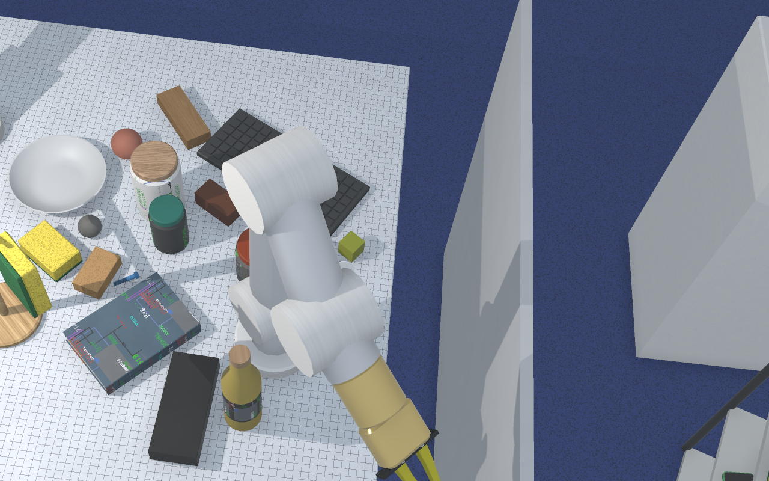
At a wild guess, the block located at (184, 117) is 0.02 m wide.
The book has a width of 0.18 m.
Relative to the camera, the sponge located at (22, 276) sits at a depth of 1.26 m.
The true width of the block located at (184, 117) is 0.05 m.
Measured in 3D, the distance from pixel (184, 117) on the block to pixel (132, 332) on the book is 0.45 m.
